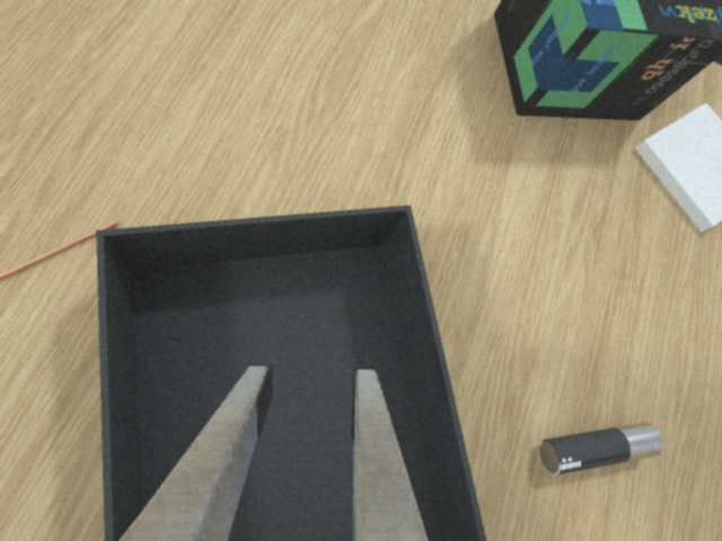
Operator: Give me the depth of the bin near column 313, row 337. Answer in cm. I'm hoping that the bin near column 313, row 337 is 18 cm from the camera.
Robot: 25.7 cm
